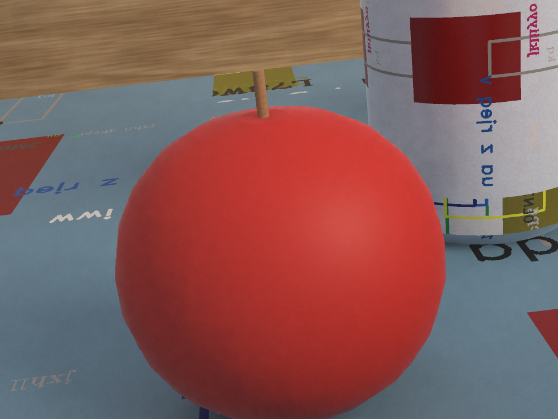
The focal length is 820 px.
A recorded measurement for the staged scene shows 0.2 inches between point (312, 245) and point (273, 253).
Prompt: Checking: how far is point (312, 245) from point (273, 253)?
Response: 0.2 inches

